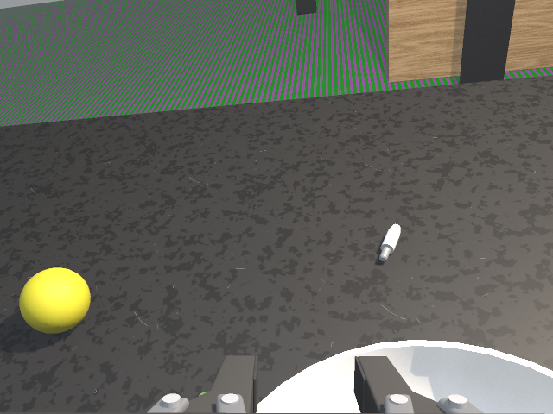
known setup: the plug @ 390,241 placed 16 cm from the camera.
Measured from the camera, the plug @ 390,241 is 16 cm away.
